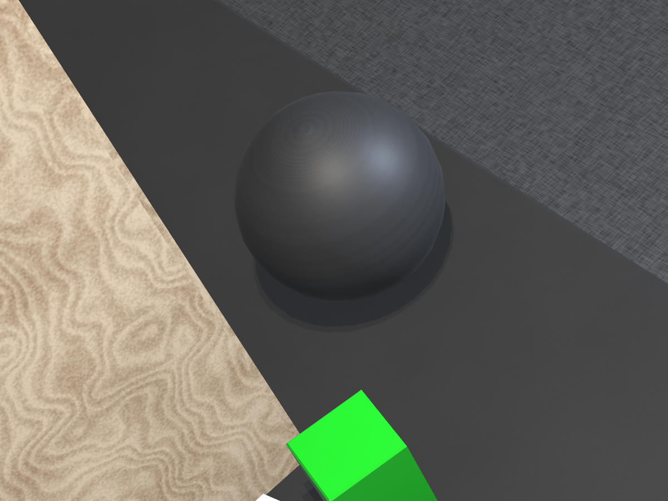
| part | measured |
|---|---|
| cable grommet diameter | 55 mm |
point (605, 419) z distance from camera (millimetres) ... 535
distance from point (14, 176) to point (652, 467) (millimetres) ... 217
